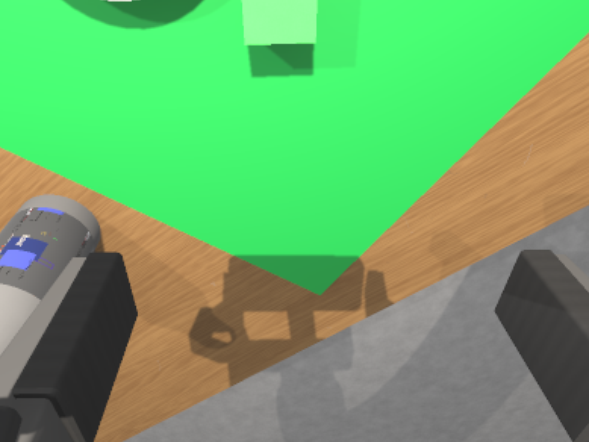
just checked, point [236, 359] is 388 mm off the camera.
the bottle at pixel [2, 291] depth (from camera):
200 mm
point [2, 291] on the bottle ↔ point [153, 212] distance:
102 mm
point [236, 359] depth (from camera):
388 mm
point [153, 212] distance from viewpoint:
280 mm
